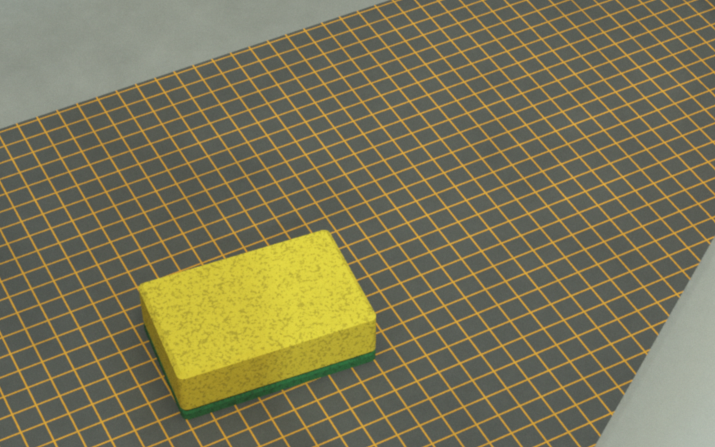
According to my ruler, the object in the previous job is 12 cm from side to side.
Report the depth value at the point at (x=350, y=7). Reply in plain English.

About 207.3 cm.

